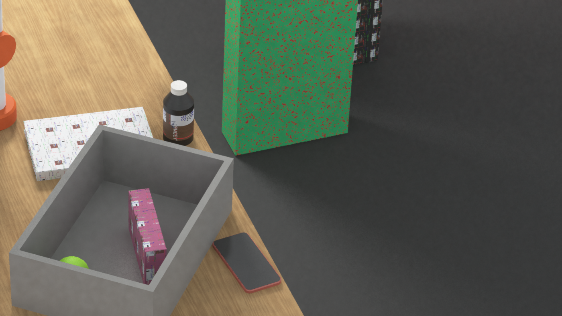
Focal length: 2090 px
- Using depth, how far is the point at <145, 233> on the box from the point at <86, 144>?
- around 0.24 metres
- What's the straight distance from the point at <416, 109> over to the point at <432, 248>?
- around 0.53 metres
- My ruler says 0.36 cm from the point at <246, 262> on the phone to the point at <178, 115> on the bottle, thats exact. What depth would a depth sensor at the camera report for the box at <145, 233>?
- around 3.59 metres
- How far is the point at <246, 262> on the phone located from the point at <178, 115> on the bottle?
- I think there's been a mix-up: it looks like 0.36 metres, not 0.36 cm.
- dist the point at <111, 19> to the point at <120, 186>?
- around 0.54 metres
